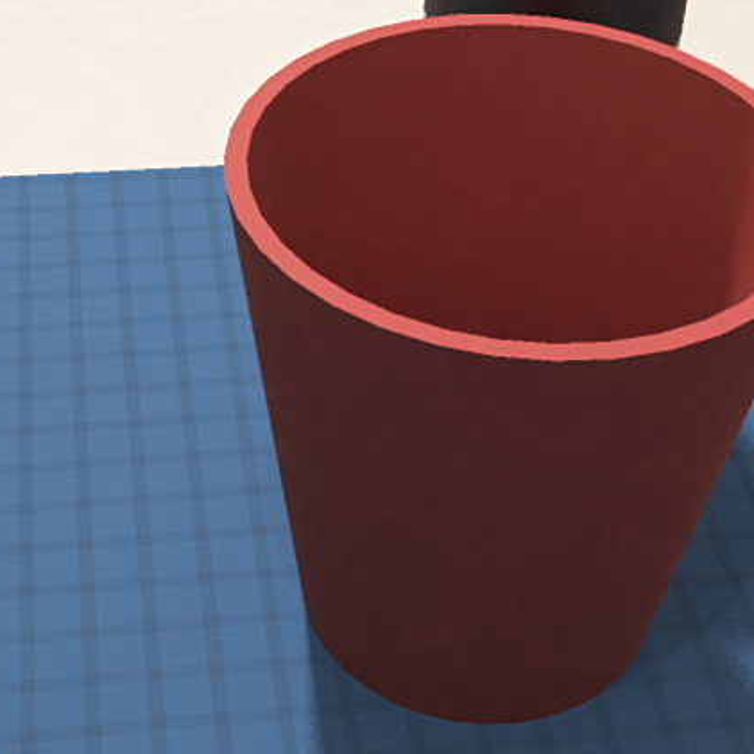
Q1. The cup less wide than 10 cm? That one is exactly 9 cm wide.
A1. yes

